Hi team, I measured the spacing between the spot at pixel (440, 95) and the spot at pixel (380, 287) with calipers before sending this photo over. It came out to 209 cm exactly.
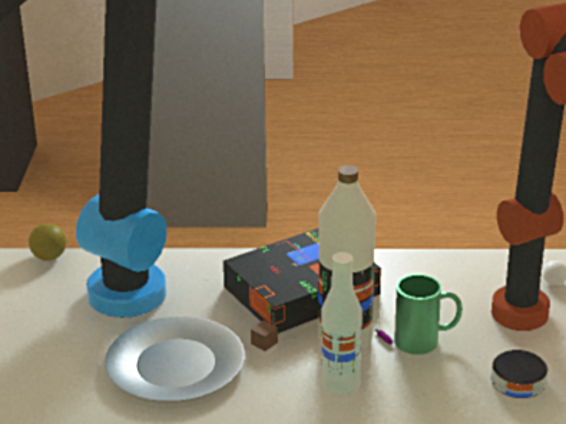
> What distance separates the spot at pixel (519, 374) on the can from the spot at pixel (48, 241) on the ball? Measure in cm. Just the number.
78
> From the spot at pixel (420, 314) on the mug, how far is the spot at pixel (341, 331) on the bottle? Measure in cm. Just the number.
15
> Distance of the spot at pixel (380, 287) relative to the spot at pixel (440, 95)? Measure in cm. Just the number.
209
